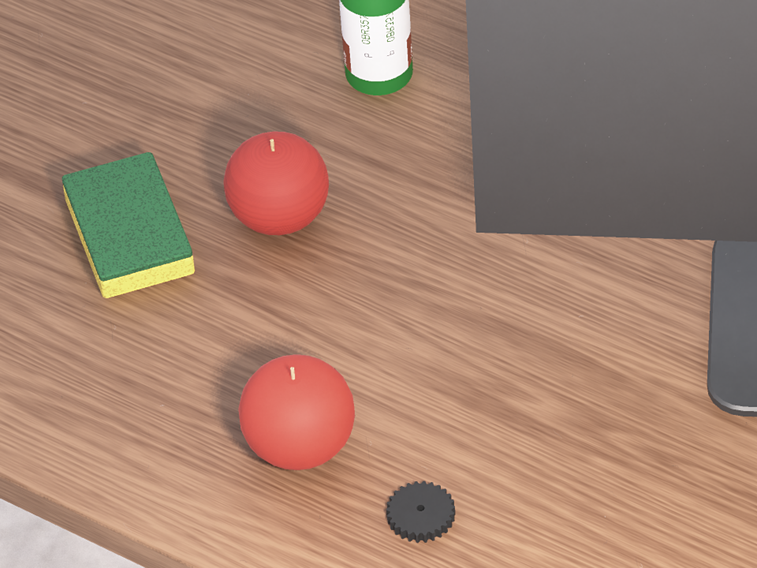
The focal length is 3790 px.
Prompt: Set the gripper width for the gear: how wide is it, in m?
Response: I'd estimate 0.05 metres.

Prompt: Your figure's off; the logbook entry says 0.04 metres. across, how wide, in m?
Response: 0.04 metres, going by the figure you gave.

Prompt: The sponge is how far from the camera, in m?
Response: It's 2.37 metres away.

